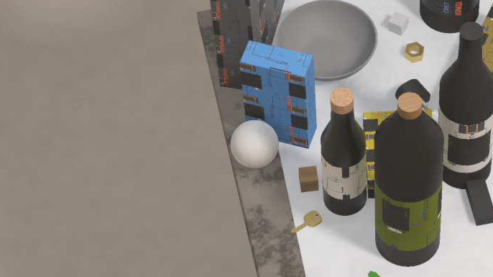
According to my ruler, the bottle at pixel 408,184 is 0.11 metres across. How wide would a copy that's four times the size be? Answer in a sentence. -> That comes to 0.44 metres.
